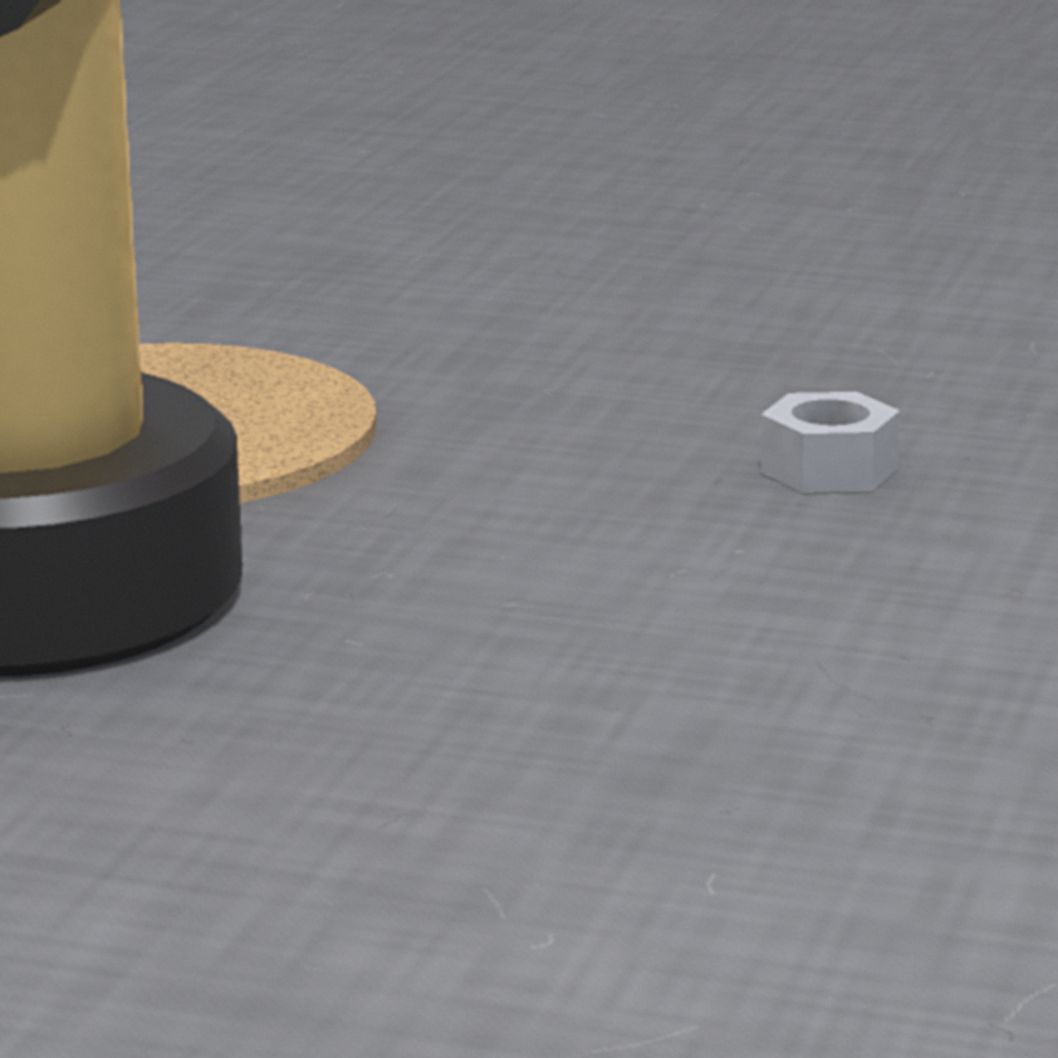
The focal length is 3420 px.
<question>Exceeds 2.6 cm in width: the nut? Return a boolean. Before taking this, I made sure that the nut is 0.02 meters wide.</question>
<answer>false</answer>
